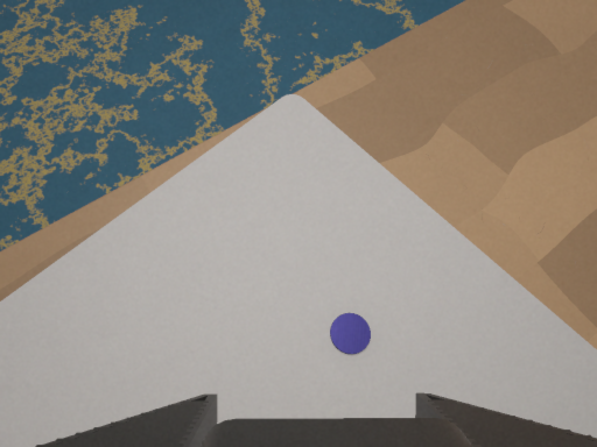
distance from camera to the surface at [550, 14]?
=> roughly 0.388 meters
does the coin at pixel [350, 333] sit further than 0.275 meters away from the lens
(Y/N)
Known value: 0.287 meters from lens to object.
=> Y
